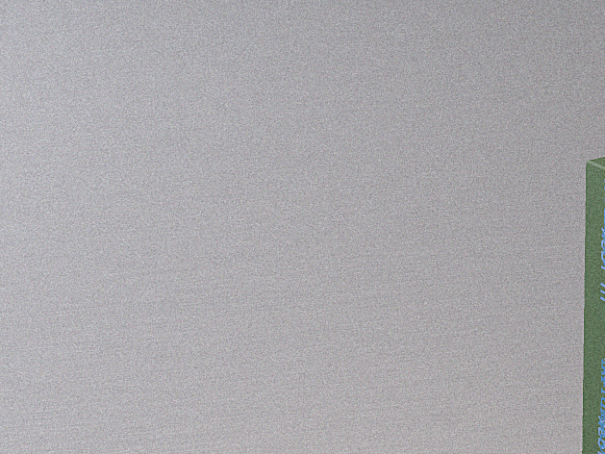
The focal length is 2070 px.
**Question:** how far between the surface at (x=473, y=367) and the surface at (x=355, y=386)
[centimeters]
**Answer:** Around 6.5 centimeters.

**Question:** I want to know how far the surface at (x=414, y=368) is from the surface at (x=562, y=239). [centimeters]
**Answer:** roughly 20.6 centimeters

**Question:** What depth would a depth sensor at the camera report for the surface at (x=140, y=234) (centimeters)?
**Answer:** It's roughly 128.6 centimeters from the lens.

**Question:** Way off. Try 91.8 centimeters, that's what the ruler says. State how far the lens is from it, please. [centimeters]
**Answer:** It's 91.8 centimeters away.

